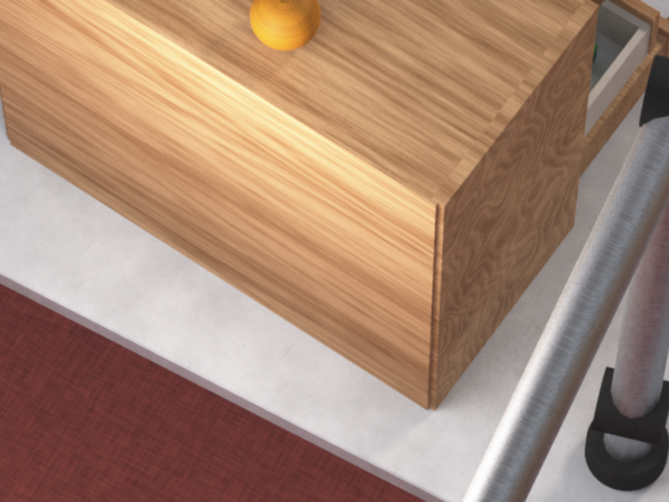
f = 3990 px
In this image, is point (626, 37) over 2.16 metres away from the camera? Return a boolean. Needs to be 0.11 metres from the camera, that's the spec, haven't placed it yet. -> True.
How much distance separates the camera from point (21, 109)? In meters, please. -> Estimated at 3.87 metres.
